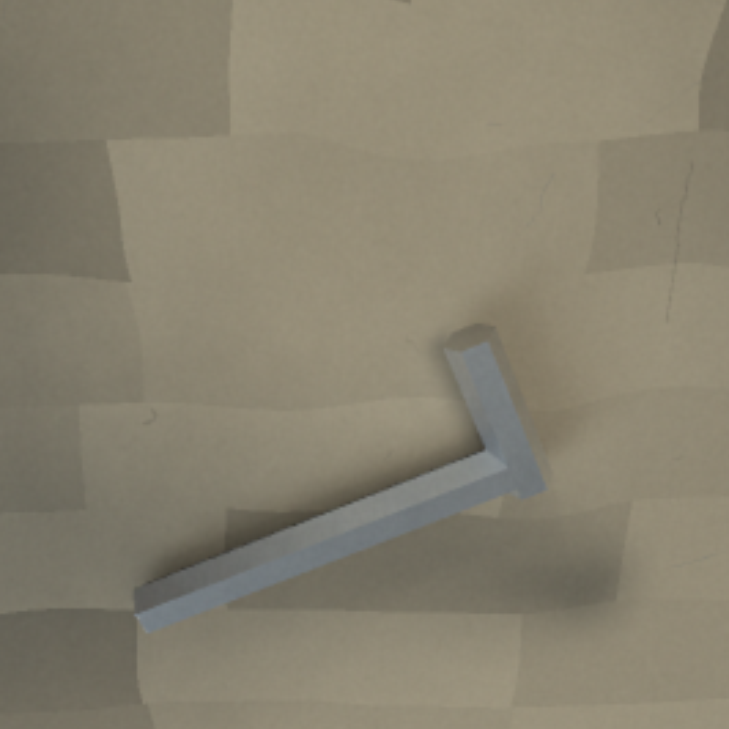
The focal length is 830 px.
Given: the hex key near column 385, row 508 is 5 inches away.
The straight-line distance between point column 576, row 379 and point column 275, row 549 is 2 inches.
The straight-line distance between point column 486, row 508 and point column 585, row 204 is 2 inches.
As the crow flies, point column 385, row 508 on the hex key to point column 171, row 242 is 2 inches.
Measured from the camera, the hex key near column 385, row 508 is 5 inches away.
